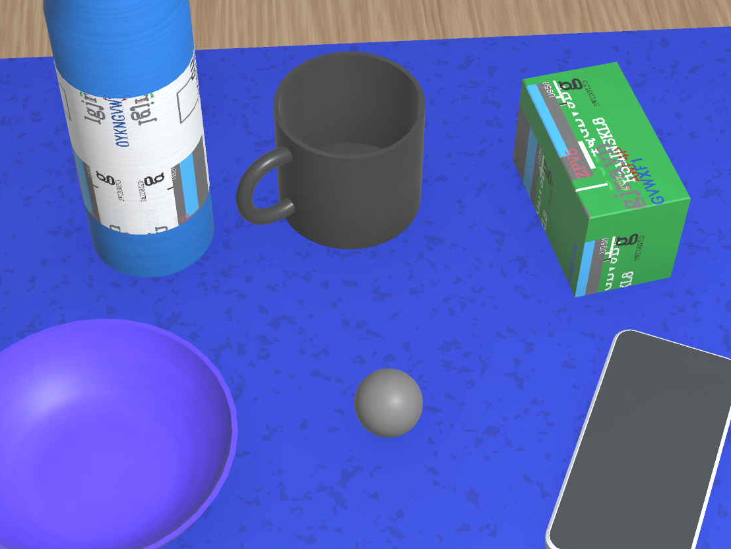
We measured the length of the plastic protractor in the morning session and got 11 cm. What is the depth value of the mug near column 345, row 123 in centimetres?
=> approx. 96 centimetres
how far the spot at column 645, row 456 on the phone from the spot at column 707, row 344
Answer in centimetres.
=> approx. 9.5 centimetres
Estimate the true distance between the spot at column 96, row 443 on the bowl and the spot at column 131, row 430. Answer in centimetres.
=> approx. 2 centimetres
